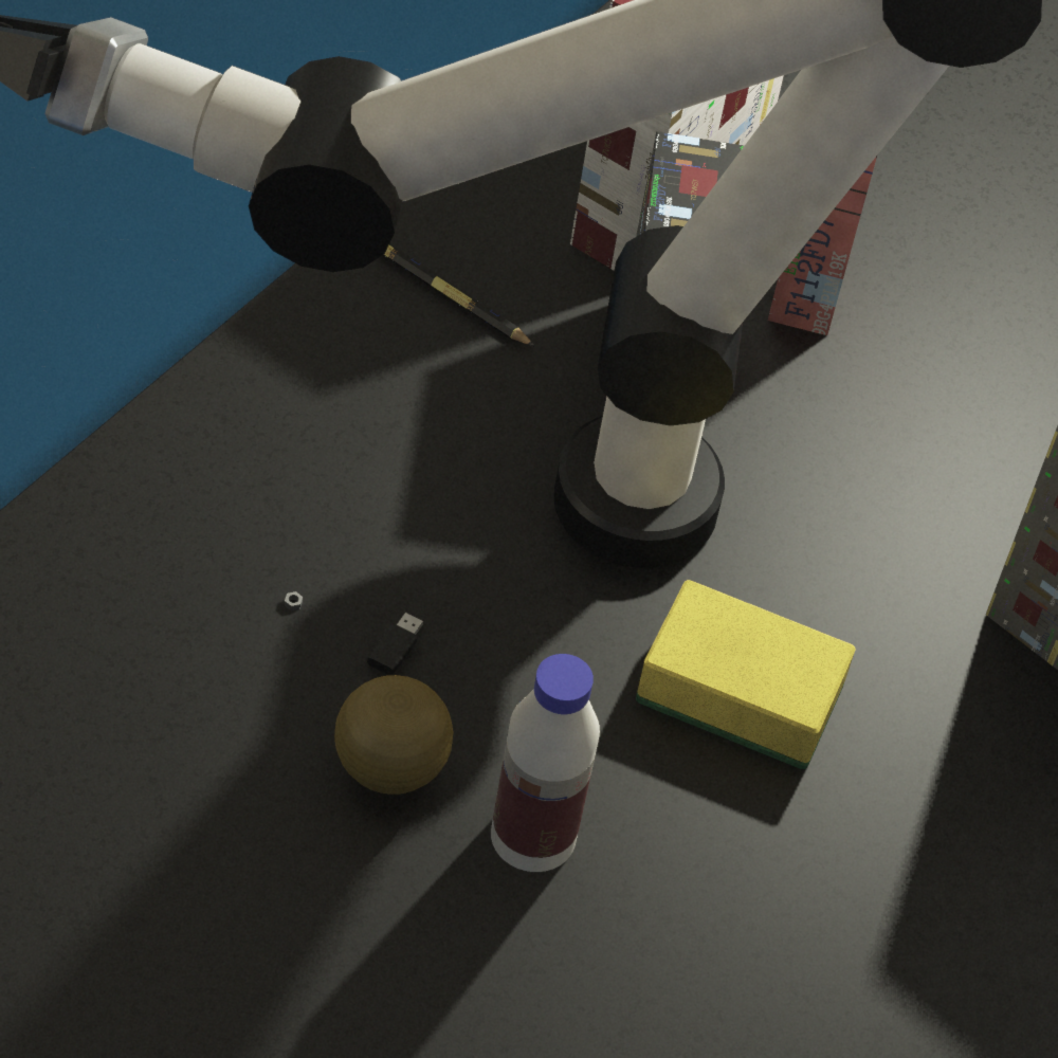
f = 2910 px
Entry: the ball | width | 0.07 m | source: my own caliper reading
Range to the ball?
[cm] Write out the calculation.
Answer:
Real span ≈ 7.0 cm (your figure)
Endpoints: (334, 734), (452, 734)
Span in pixels = 452 - 334 = 118 px
Distance = focal length × real span / span in pixels = 2910 × 7.0 / 118 = 172.6 cm
